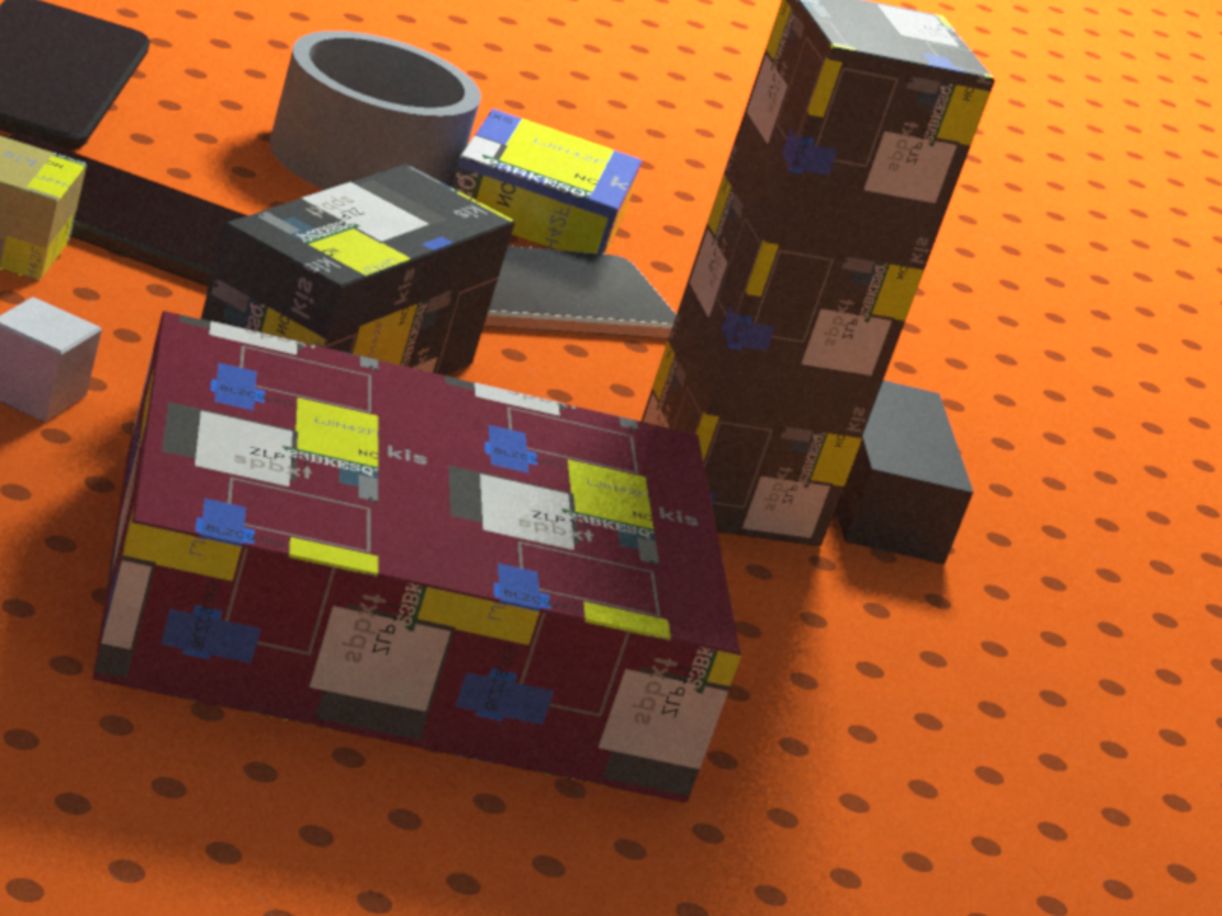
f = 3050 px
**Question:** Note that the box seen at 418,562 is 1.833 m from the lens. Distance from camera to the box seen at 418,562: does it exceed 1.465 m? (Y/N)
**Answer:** Y

